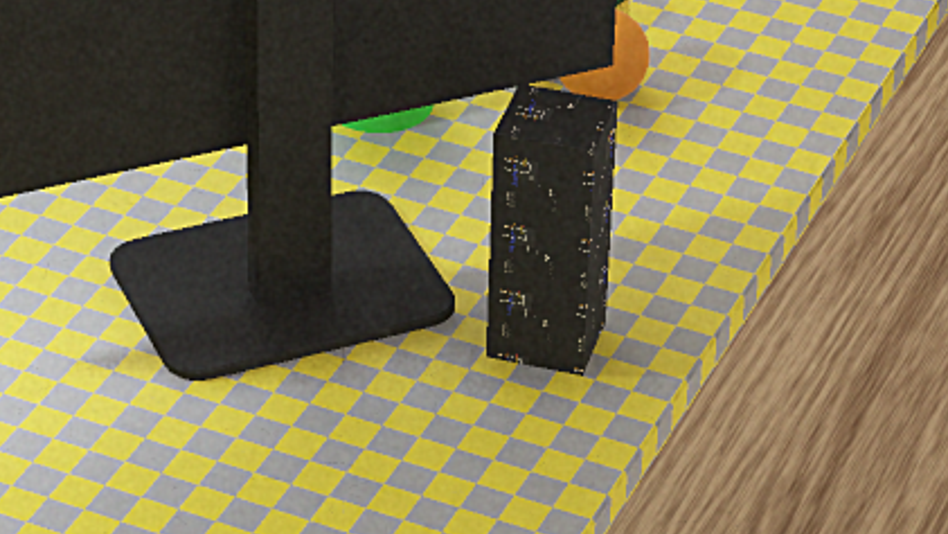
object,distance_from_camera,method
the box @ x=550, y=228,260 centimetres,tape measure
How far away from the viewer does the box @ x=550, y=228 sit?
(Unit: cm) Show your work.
Distance from the camera = 260.0 cm (as stated)
No estimate is needed, so the answer is 260.0 cm.
